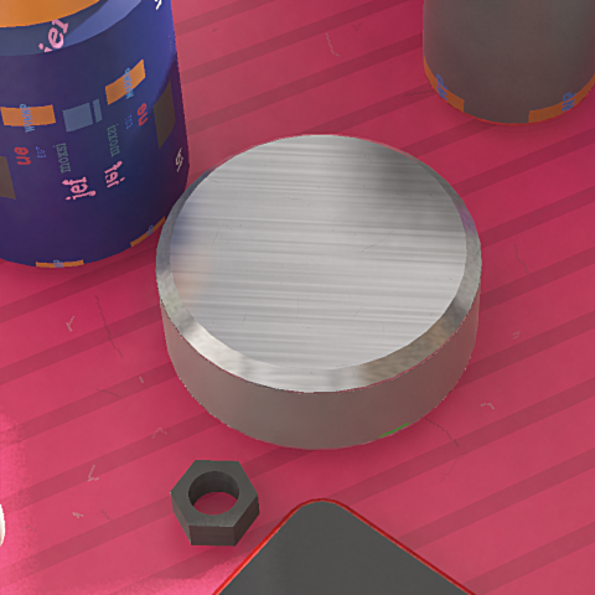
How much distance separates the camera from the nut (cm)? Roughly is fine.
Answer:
51 centimetres.
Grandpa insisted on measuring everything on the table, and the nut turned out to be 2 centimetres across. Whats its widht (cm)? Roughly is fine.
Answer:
2 centimetres.
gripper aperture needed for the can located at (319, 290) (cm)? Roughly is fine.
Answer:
8 centimetres.
